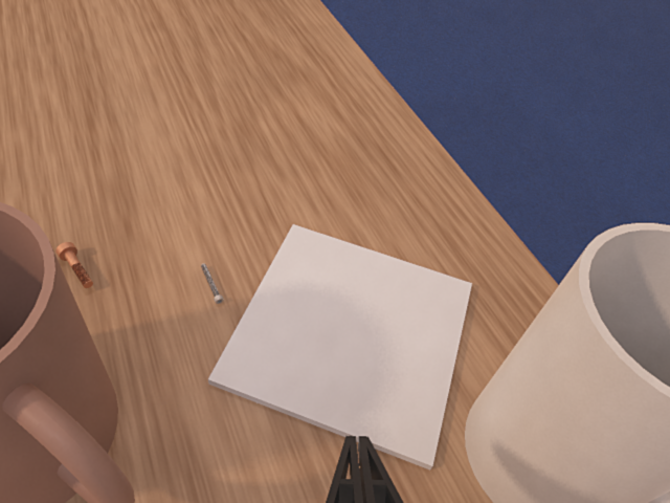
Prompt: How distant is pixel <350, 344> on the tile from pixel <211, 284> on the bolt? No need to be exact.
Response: 8 centimeters

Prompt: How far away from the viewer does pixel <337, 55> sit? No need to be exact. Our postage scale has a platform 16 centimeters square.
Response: 44 centimeters

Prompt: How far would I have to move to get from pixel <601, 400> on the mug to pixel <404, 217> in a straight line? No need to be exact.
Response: 19 centimeters

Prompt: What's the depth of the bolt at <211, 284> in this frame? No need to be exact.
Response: 28 centimeters

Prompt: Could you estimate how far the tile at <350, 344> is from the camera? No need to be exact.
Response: 26 centimeters

